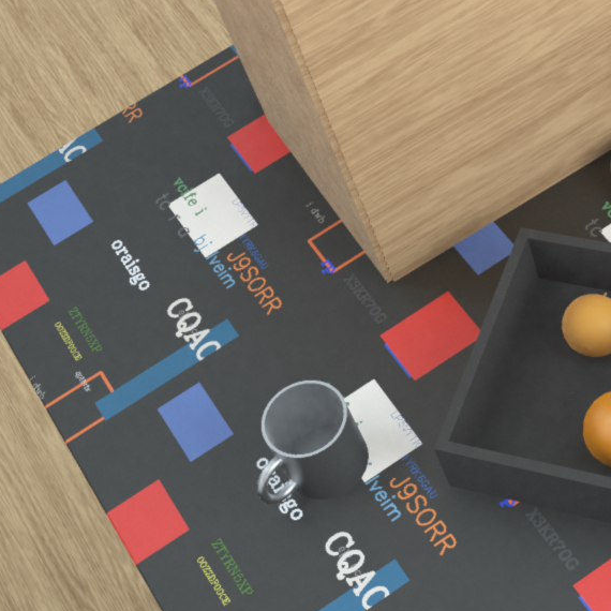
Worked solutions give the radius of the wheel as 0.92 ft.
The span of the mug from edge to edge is 0.3 ft.
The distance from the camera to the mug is 5.4 ft.
